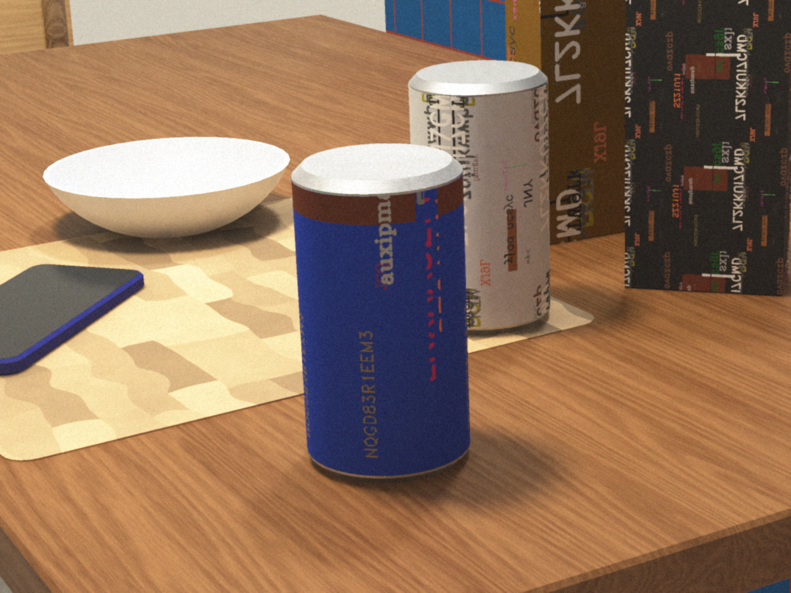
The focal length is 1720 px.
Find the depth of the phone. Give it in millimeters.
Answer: roughly 864mm
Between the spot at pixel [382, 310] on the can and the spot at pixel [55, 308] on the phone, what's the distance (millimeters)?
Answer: roughly 275mm
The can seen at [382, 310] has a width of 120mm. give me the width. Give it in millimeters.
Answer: 120mm
